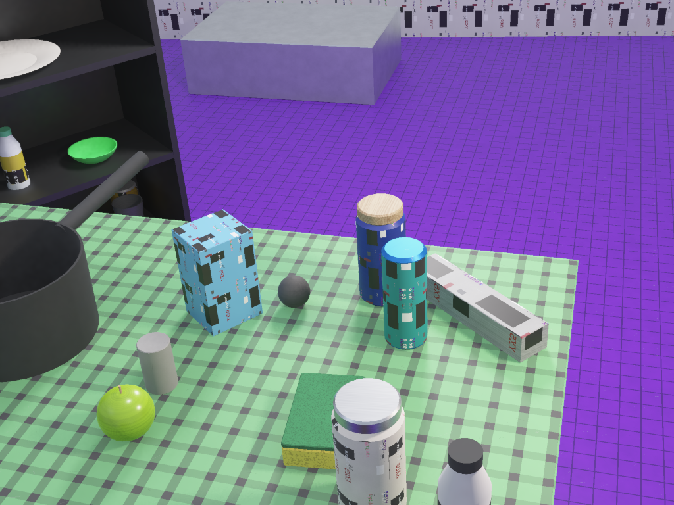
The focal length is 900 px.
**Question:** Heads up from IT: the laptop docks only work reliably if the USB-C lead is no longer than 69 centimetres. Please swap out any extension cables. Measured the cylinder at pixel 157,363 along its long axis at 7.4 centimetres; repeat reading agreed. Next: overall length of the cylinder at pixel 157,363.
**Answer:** 7.4 centimetres

